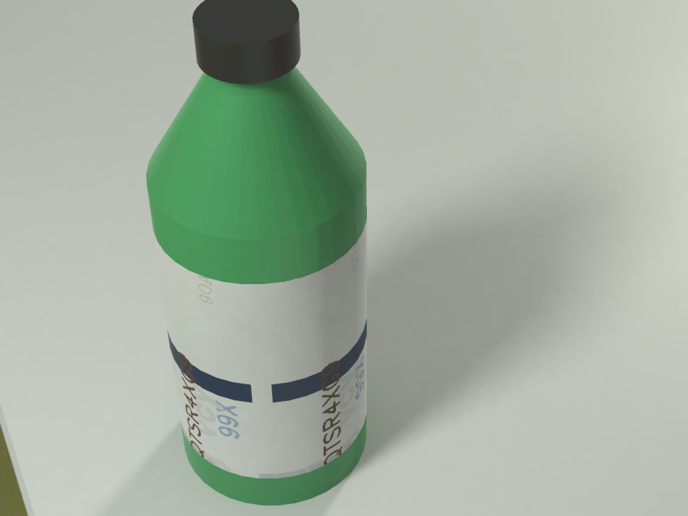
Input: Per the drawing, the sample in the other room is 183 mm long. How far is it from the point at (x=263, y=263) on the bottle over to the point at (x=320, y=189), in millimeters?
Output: 27
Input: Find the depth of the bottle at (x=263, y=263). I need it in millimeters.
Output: 375
